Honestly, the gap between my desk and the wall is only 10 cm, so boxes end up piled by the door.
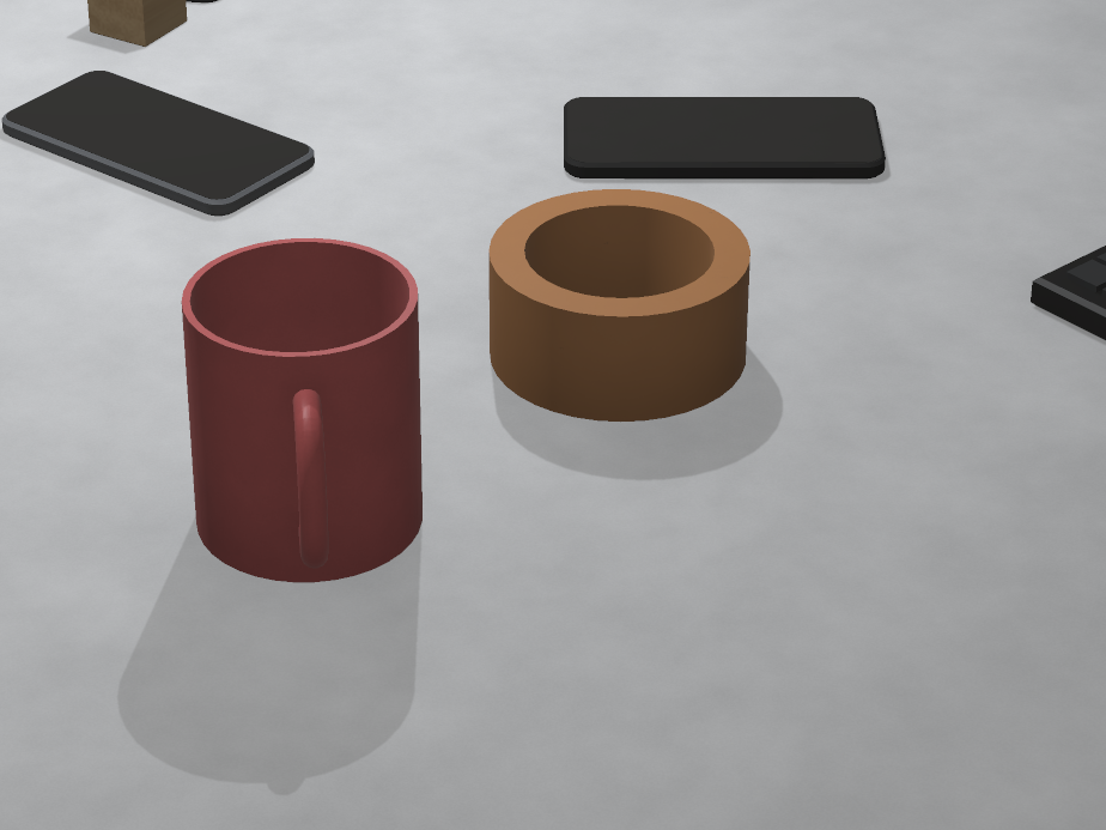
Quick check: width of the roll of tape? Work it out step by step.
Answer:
Distance ≈ 120.1 cm
Edges: (490, 305), (747, 305)
Size in the image = 747 − 490 = 257 px
Focal length ≈ 3030 px
Real size = distance × size in the image ÷ focal length = 120.1 × 257 ÷ 3030 = 10.2 cm
